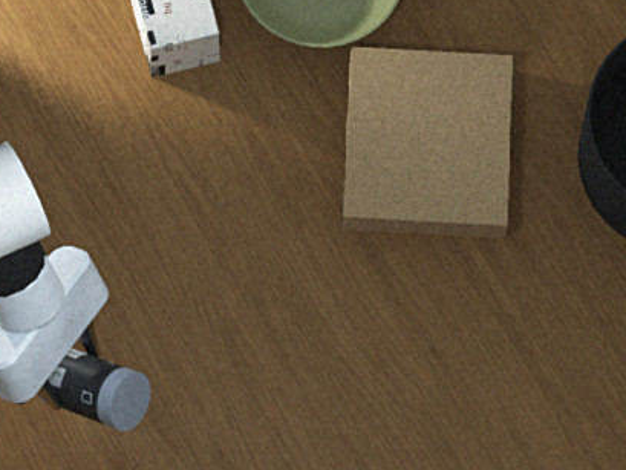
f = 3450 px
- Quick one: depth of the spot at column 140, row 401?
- 2.92 meters
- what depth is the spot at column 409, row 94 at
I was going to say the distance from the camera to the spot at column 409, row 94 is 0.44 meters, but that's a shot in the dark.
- 3.28 meters
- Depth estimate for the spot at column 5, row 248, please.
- 2.77 meters
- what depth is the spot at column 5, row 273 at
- 2.8 meters
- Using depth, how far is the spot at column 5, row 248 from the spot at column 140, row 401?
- 0.22 meters
